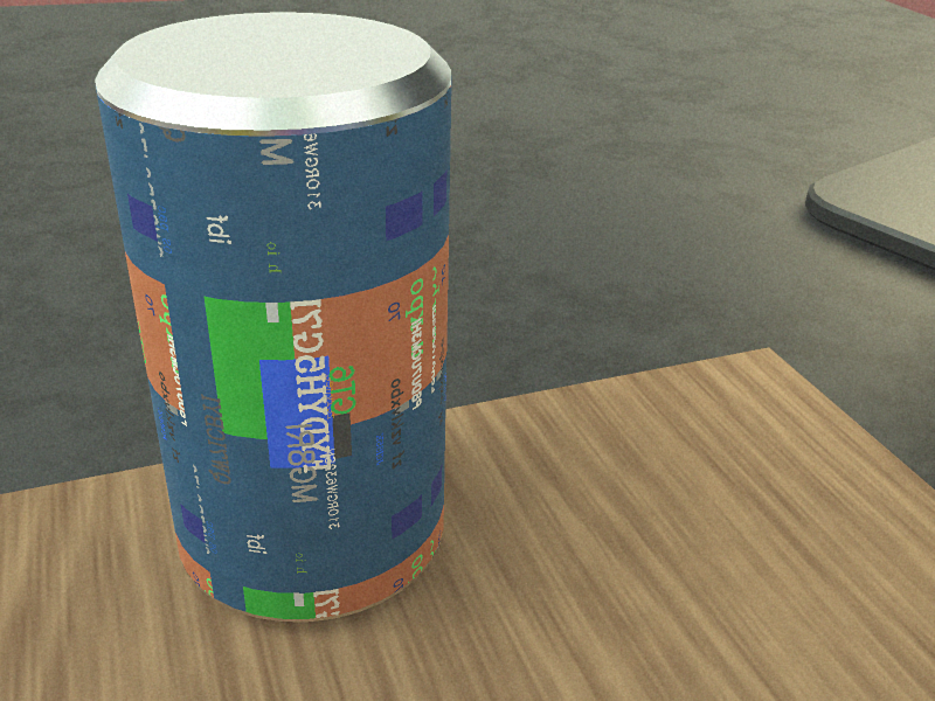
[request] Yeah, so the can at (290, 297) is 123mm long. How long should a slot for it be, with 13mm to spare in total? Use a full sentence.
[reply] That would be 136mm.
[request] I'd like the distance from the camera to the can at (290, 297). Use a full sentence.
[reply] The camera sees the can at (290, 297) at a depth of 164mm.
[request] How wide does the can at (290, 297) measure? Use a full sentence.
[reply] The true width of the can at (290, 297) is 58mm.
